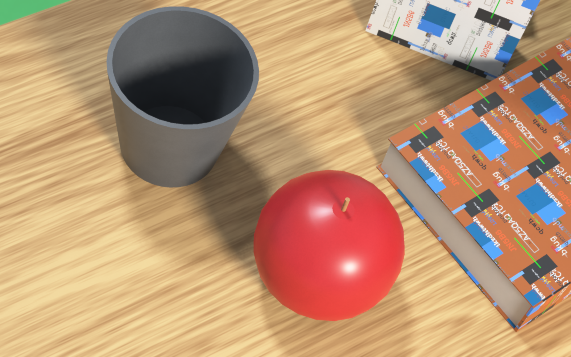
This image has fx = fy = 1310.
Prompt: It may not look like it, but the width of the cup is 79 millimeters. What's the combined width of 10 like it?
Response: It works out to 790 millimeters.

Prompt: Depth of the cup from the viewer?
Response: The camera is separated from the cup by 768 millimeters.

